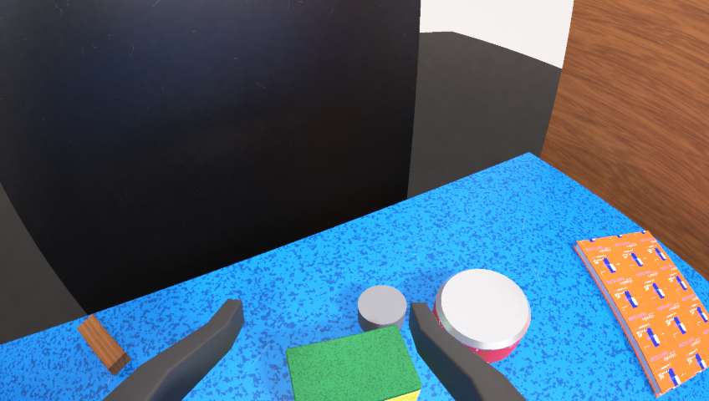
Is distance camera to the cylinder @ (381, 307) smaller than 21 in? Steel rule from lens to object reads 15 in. Yes.
